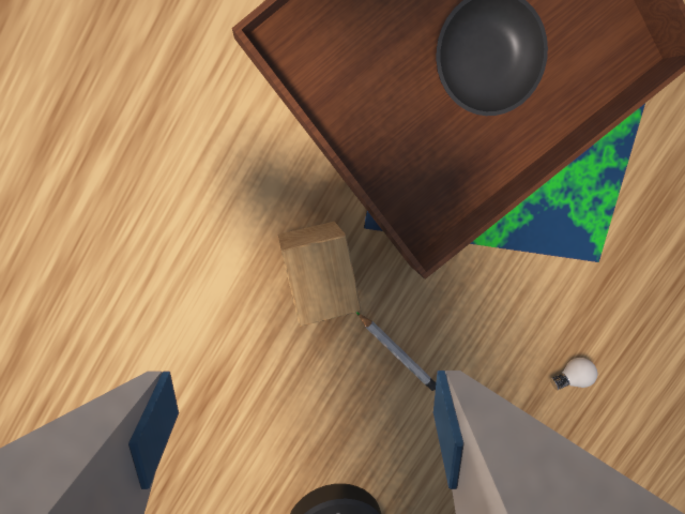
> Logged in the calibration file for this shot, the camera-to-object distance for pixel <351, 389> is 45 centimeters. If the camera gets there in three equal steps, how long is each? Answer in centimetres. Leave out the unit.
15
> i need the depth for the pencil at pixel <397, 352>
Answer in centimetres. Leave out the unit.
44
